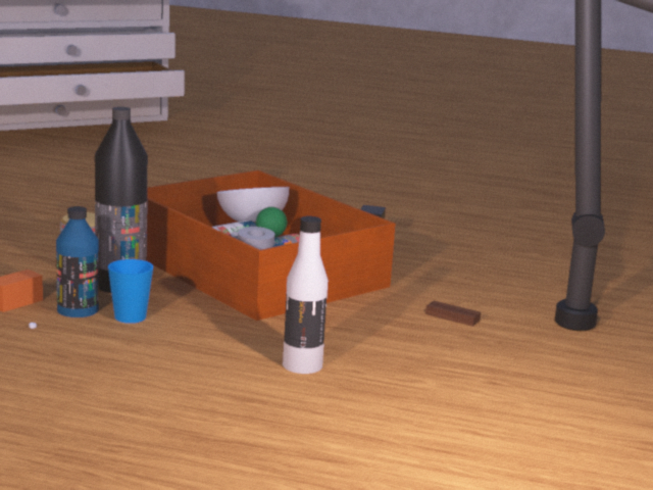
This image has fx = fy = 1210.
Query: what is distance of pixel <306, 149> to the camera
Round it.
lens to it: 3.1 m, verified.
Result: 3.1 m.
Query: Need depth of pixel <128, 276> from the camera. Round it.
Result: 1.9 m.
